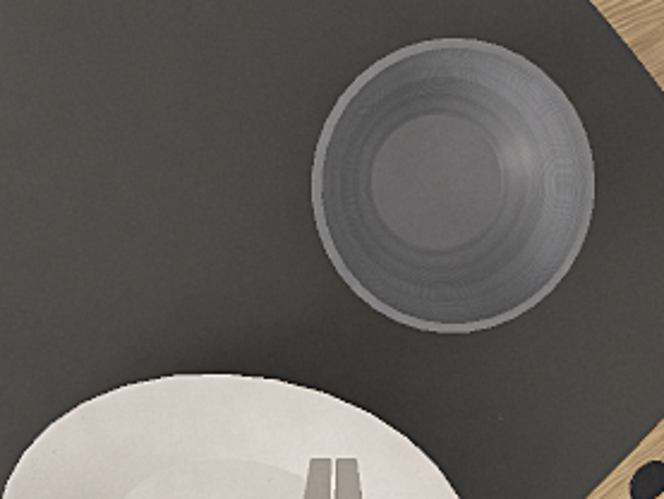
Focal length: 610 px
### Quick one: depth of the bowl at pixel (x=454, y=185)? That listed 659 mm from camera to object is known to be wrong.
220 mm

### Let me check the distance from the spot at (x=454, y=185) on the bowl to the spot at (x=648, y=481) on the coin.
176 mm

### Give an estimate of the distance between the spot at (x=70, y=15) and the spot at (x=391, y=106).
125 mm

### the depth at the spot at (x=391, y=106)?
207 mm

